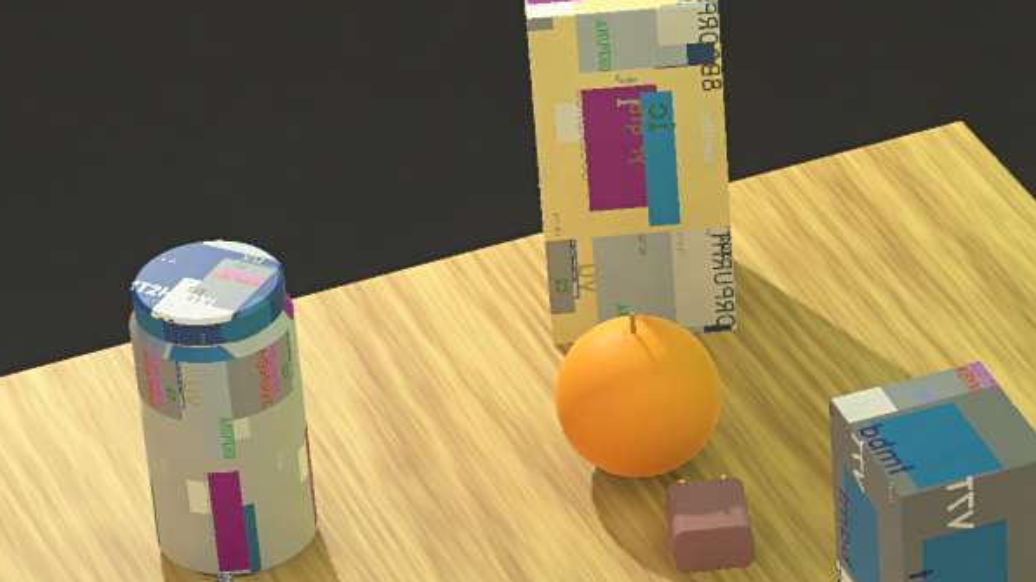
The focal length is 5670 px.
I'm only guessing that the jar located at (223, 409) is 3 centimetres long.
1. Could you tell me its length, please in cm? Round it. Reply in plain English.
About 15 centimetres, I think.
